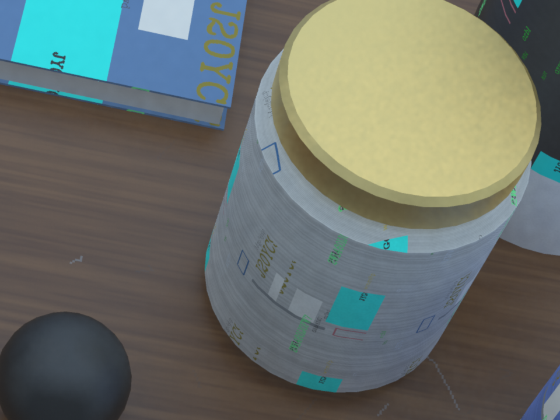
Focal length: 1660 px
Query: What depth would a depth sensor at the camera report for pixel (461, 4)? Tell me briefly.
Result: Close to 24.8 inches.
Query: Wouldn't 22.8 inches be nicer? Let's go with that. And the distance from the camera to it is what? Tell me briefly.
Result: Pixel (461, 4) sits about 24.8 inches away.
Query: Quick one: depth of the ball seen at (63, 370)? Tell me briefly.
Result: The ball seen at (63, 370) sits about 18.5 inches away.
